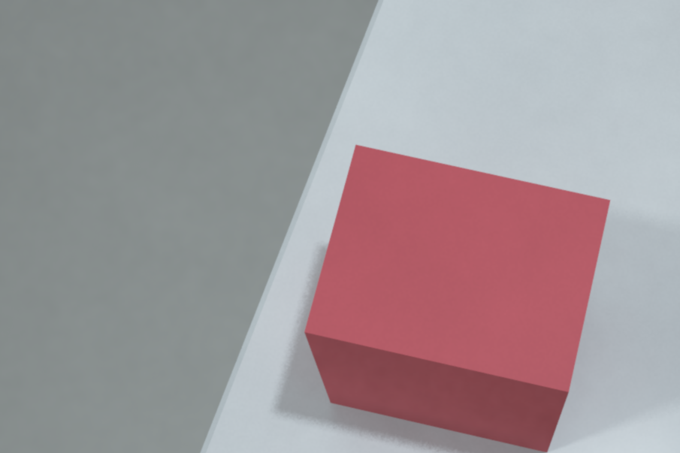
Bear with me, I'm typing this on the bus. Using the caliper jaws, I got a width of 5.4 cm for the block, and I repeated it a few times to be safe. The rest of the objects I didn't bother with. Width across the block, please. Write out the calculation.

True size: about 5.4 cm (your figure)
There's nothing to calculate: the width is 5.4 cm.
